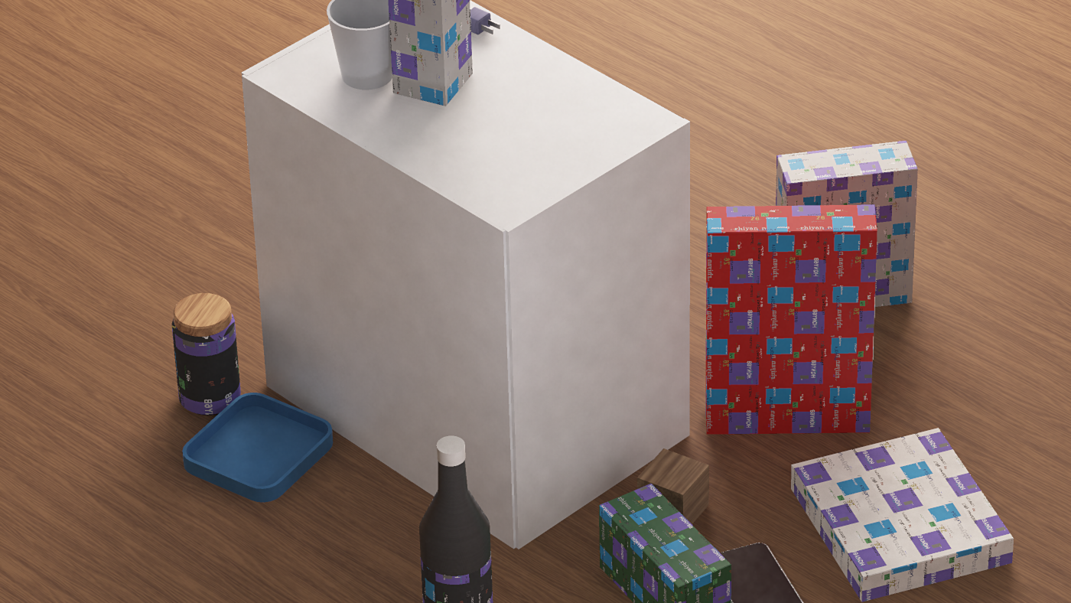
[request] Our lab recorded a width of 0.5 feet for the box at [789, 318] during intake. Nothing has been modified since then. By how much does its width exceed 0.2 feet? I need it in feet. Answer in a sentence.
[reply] That comes to 0.3 feet.
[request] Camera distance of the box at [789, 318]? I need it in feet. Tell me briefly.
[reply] 12.3 feet from the camera.
